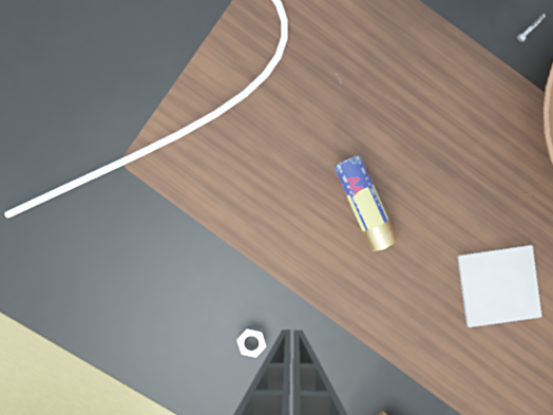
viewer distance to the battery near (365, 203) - 34 cm
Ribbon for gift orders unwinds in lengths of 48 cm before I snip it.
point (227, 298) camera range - 37 cm
